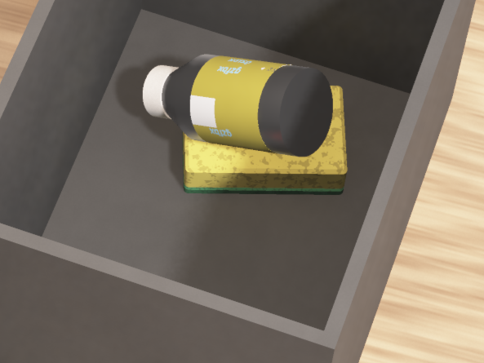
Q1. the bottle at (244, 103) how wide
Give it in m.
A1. 0.05

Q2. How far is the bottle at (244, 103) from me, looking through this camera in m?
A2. 1.53

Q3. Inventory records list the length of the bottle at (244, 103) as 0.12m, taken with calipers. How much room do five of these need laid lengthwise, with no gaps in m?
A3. 0.6

